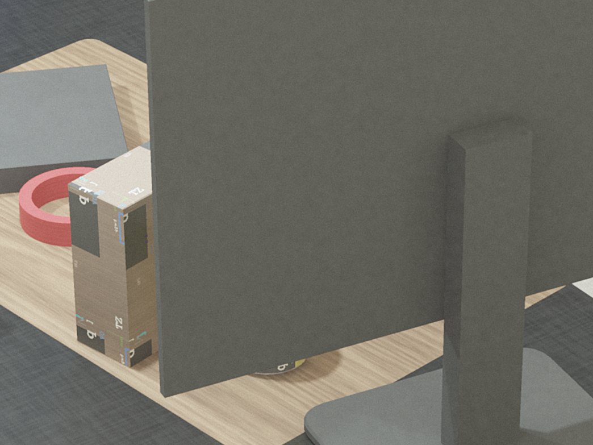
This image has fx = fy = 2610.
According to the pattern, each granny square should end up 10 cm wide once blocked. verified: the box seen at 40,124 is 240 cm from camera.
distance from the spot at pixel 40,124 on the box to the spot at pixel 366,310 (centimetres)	60
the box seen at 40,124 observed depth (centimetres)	240
